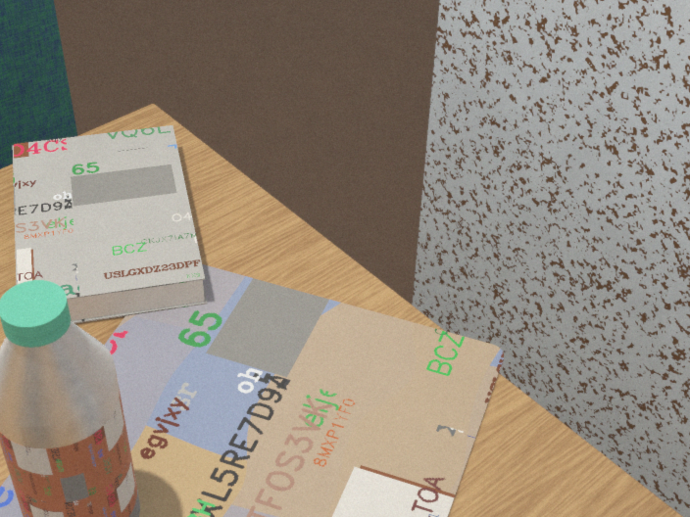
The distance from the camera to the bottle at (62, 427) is 0.5 m.
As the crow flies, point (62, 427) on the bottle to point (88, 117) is 1.714 m.
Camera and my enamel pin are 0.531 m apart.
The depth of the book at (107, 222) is 0.74 m.
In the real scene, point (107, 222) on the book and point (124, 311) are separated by 0.07 m, point to point.
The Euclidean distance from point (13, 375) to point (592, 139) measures 0.666 m.
